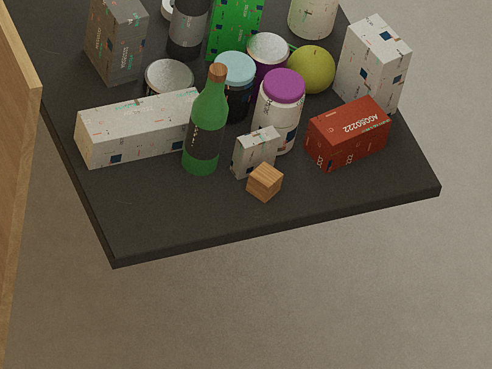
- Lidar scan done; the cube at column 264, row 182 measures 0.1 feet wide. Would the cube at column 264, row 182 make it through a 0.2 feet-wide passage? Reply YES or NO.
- YES
